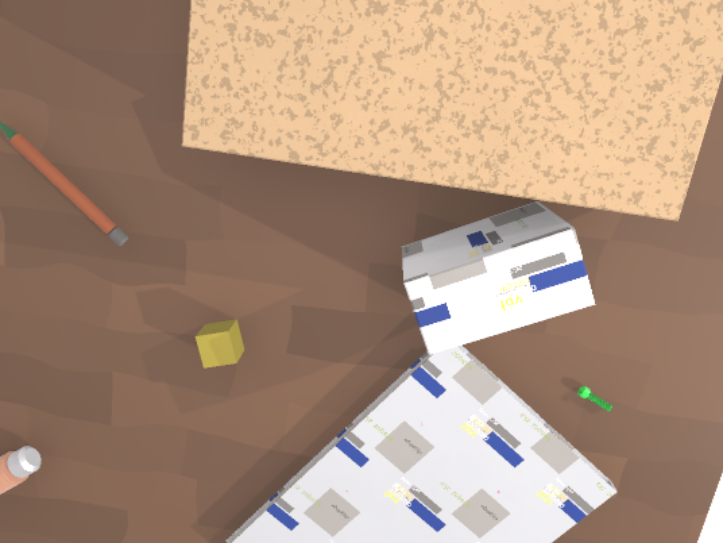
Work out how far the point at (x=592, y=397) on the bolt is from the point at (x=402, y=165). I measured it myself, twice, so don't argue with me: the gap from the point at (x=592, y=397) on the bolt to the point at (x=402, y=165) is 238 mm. 238 mm.
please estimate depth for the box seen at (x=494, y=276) Around 342 mm.
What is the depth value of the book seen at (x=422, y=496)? Around 470 mm.
